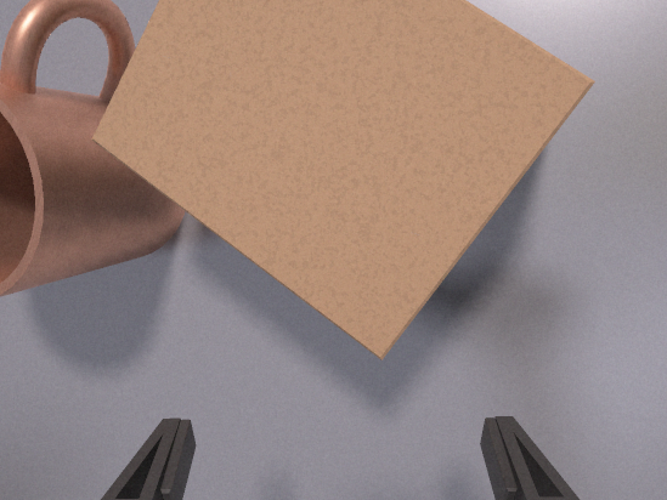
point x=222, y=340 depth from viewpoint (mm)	244
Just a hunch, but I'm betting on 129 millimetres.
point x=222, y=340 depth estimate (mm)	244
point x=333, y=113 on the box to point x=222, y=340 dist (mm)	140
